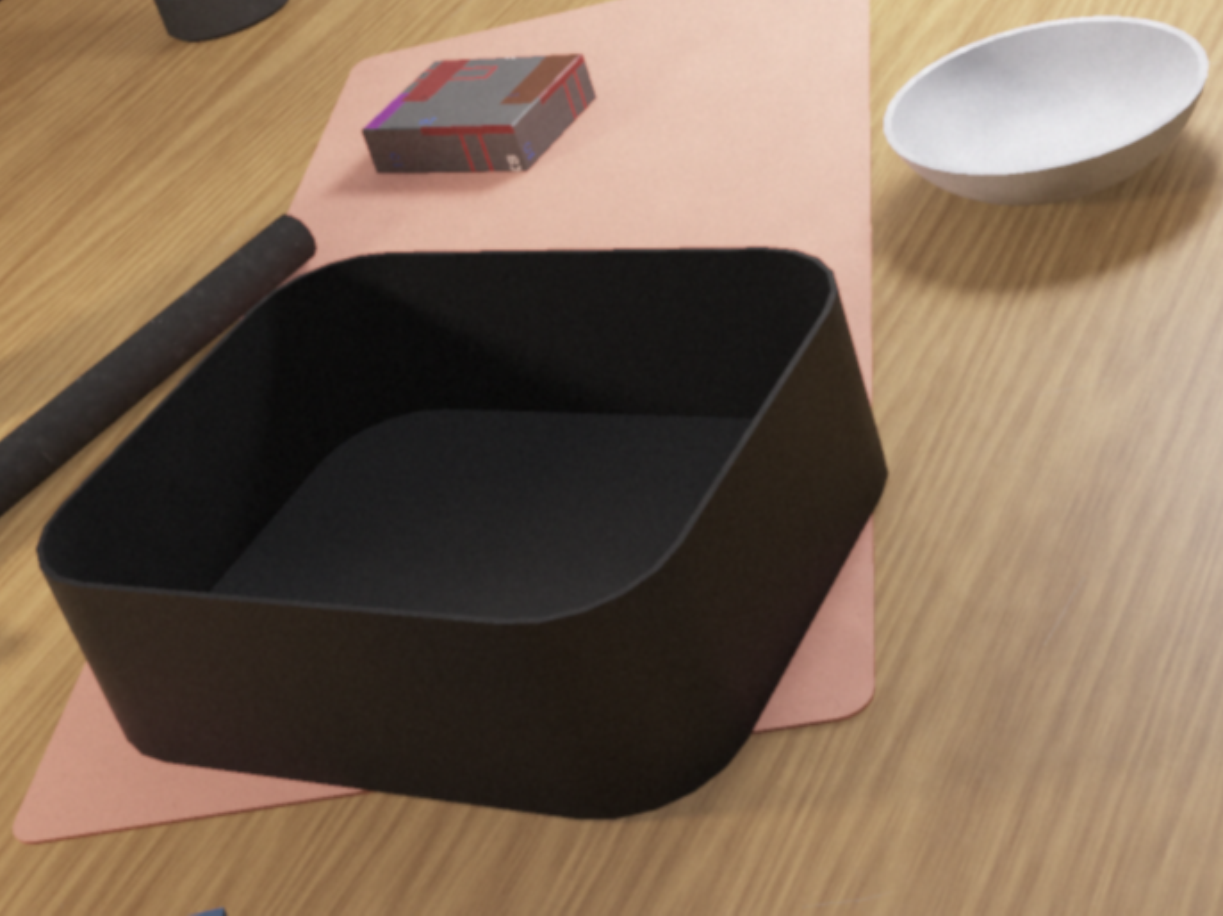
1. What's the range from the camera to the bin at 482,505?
Around 83 cm
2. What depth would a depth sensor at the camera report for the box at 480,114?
Around 108 cm
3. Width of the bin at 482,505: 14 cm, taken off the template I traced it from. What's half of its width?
7 cm
